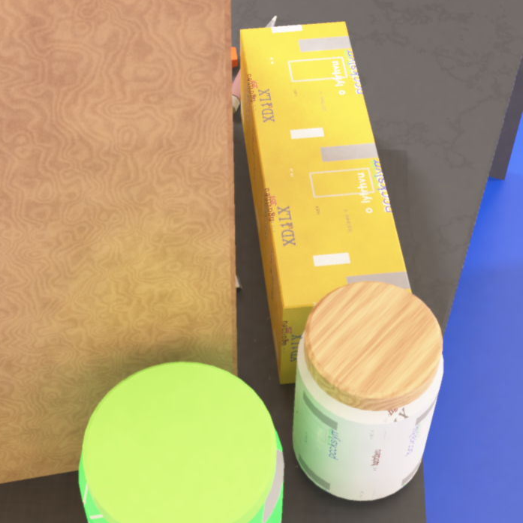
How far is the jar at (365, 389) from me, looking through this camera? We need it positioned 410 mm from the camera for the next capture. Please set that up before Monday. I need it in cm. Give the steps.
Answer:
Actual span ≈ 6.4 cm
Opposite edges: (296, 373), (434, 407)
Span in the image = √((434 - 296)² + (407 - 373)²) = 142 px
Focal length ≈ 1120 px
Distance from the camera = focal length · actual span / span in the image = 1120 · 6.4 / 142 = 50.5 cm
